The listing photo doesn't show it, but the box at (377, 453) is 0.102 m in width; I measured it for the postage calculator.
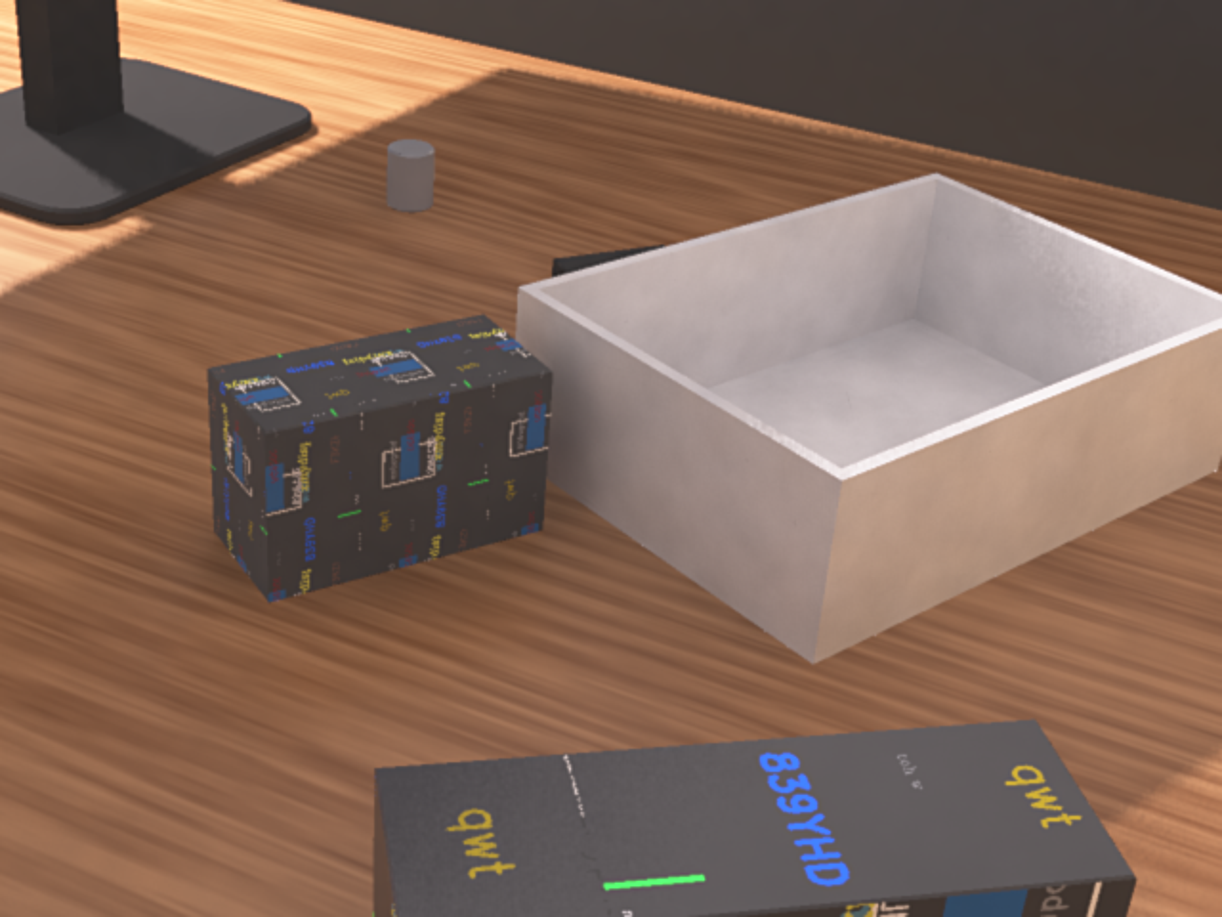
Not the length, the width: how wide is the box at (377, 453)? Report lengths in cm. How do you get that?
Physical size: about 10.2 cm (from the question)
Answer: 10.2 cm
